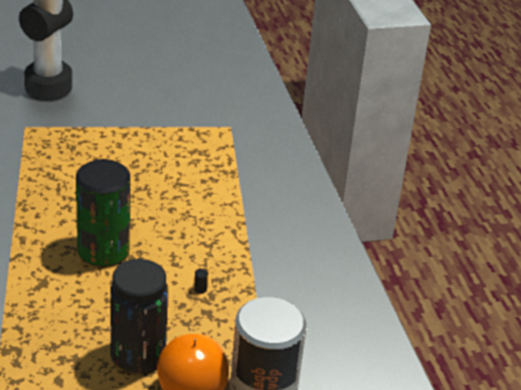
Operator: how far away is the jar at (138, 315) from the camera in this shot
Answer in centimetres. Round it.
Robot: around 118 cm
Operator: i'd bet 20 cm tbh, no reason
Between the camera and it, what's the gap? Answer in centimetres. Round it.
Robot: around 118 cm
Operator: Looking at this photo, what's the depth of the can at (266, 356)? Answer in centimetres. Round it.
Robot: around 114 cm
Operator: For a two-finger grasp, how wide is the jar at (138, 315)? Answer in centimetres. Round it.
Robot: around 6 cm
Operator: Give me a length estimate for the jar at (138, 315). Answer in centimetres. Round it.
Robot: around 13 cm
